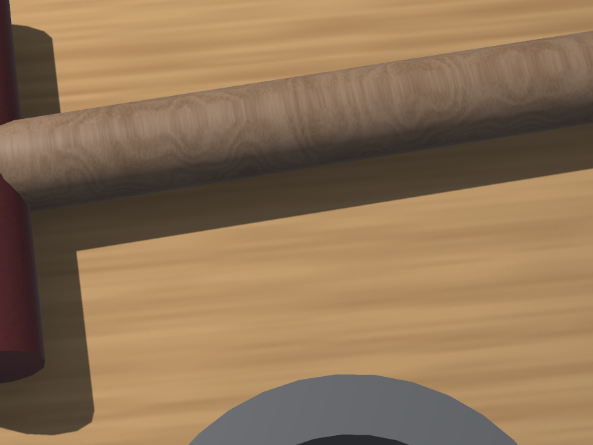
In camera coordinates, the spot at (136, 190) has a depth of 354 mm.
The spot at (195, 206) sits 367 mm from the camera.
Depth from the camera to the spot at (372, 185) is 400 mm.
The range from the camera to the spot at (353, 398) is 348 mm.
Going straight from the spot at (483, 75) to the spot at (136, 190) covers 105 mm.
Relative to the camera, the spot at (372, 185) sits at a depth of 400 mm.
